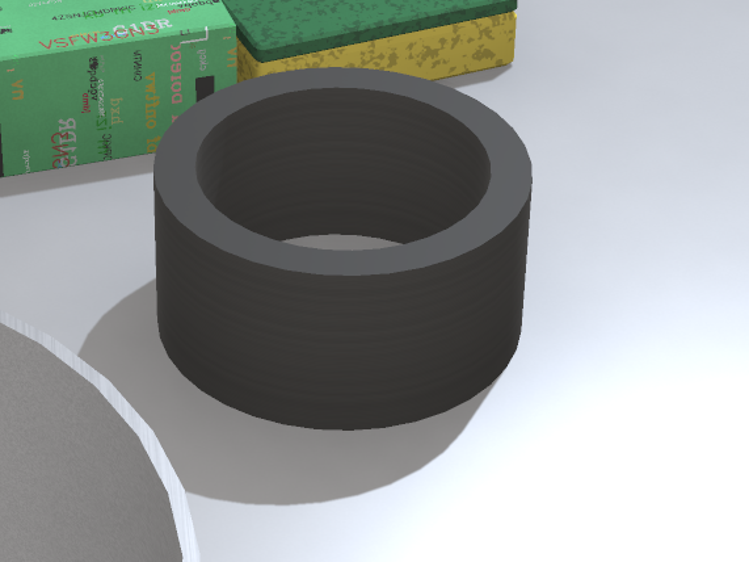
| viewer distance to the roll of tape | 63.5 centimetres |
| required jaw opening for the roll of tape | 9.5 centimetres |
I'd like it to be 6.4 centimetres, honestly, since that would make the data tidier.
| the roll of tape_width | 9.5 centimetres |
